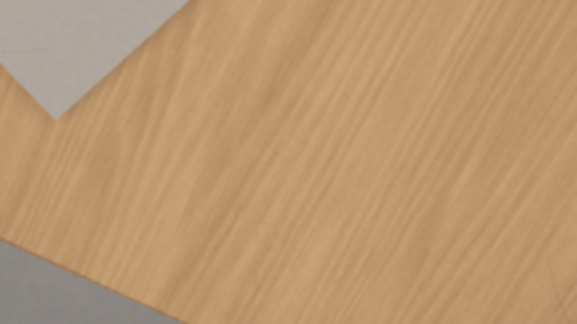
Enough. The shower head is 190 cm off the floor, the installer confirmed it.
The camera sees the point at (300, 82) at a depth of 20.6 cm.
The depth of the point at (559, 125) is 20.9 cm.
